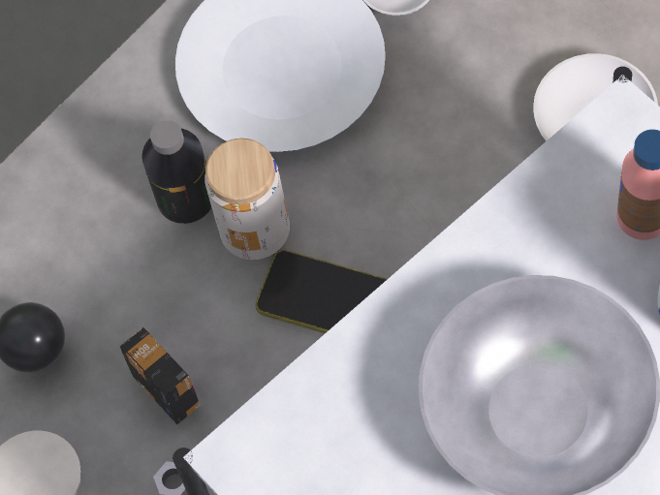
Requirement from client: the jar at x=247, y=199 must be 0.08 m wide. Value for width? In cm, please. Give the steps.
Depth ~ 196.9 cm
Edge pixels: (211, 206), (282, 191)
Size in pixels = sqrt((282 - 211)**2 + (206 - 191)**2) = 73 px
Focal length ~ 2090 px
True size = depth * size in pixels / focal length = 196.9 * 73 / 2090 = 6.9 cm
